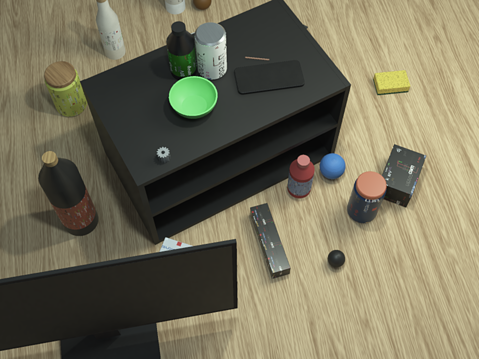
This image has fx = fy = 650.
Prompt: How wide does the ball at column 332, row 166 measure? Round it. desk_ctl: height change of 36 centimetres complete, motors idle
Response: 6 centimetres, roughly.

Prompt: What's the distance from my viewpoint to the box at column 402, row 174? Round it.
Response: I'd estimate 162 centimetres.

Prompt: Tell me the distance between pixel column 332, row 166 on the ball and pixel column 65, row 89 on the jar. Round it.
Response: Straight line: 72 centimetres.

